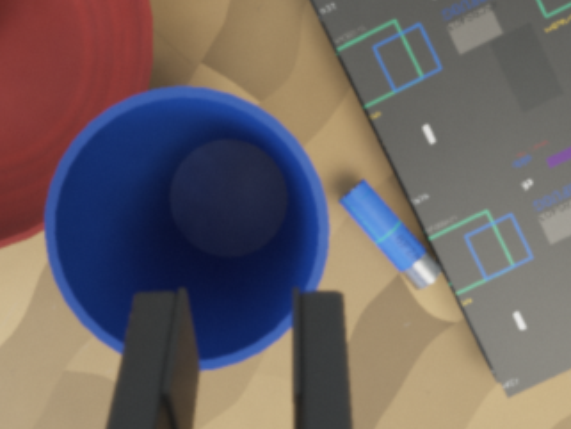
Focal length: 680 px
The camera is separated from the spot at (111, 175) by 22.1 centimetres.
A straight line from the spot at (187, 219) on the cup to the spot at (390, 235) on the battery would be 8.6 centimetres long.
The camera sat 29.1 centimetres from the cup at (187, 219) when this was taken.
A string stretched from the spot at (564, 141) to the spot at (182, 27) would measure 16.3 centimetres.
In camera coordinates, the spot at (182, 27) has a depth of 28.6 centimetres.
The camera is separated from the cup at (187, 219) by 29.1 centimetres.
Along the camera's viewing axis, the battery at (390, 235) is 27.8 centimetres out.
